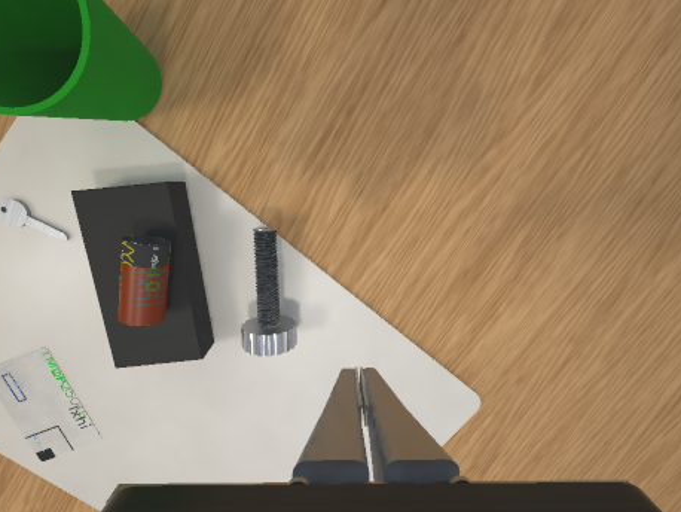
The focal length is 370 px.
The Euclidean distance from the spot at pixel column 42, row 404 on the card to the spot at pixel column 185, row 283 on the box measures 16.7 cm.
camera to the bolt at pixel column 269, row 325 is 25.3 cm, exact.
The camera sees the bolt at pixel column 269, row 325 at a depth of 25.3 cm.
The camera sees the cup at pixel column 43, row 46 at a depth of 20.8 cm.
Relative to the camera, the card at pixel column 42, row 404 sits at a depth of 28.4 cm.
